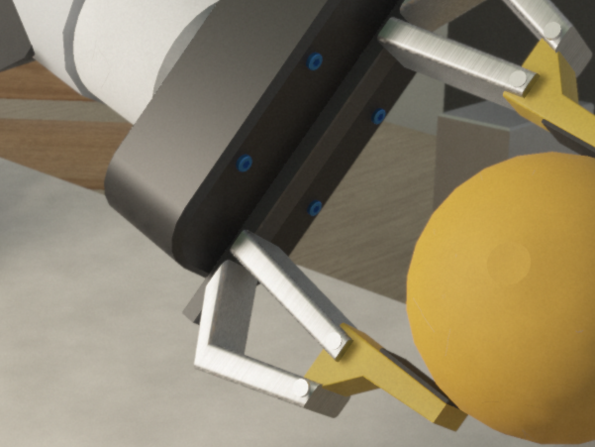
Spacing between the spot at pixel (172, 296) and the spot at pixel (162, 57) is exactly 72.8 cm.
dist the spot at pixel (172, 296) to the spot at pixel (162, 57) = 72.8 cm
